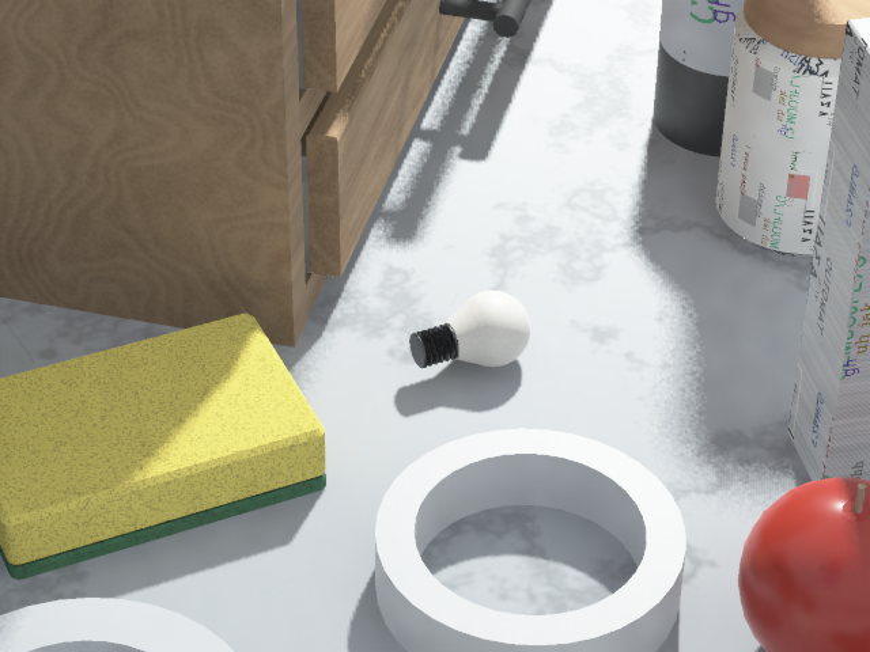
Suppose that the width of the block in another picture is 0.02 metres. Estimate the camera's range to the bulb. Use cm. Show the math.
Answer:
Real size ≈ 2.3 cm
Endpoints: (469, 299), (470, 362)
Apparent size = √((470 − 469)² + (362 − 299)²) = 63 px
Focal length ≈ 2230 px
Depth = focal length × real size / apparent size = 2230 × 2.3 / 63 = 81.4 cm
